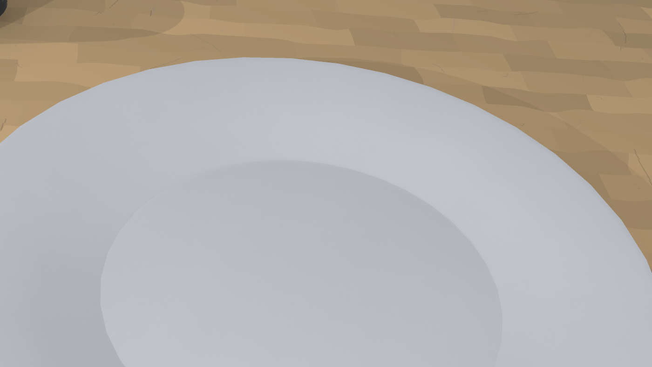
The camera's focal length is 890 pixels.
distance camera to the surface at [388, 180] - 0.38 meters.
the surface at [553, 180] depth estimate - 0.37 meters.
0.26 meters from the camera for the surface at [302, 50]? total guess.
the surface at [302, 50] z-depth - 0.46 meters.
